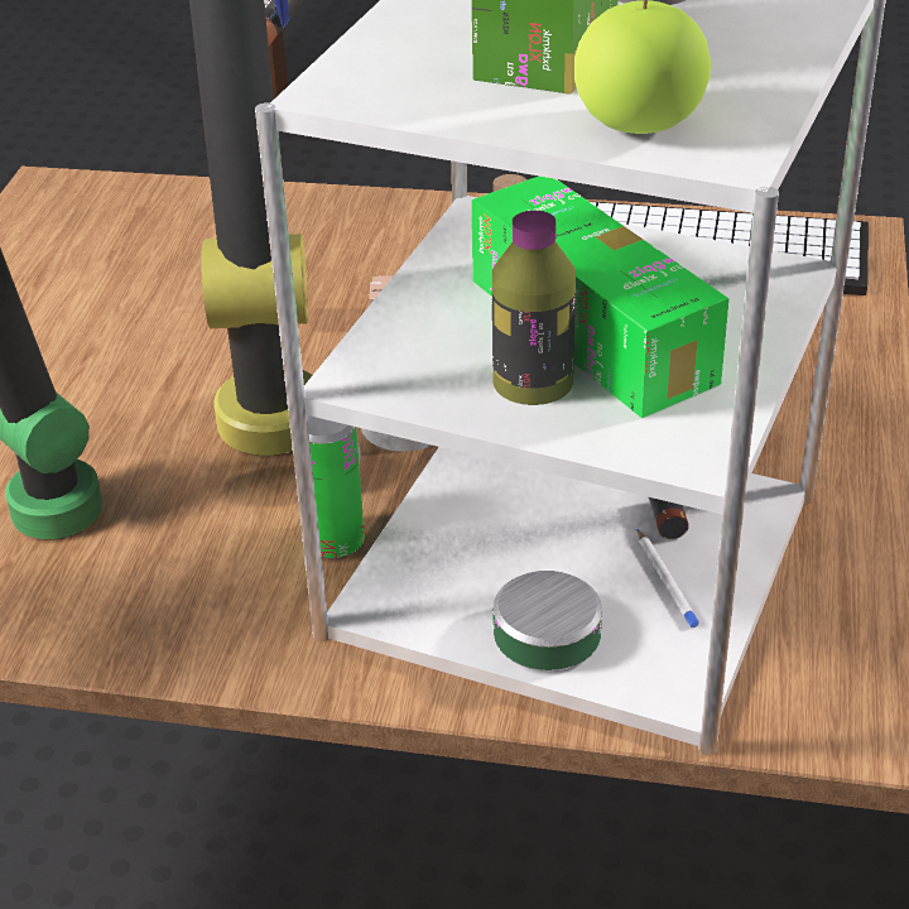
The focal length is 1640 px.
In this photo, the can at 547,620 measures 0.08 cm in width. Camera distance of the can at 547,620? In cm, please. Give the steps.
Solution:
0.08 cm can't be right, so I'll go by the picture.
Physical size ≈ 8.3 cm
Endpoints: (494, 621), (601, 621)
Apparent size = 601 - 494 = 107 px
Depth = focal length × physical size / apparent size = 1640 × 8.3 / 107 = 127.2 cm
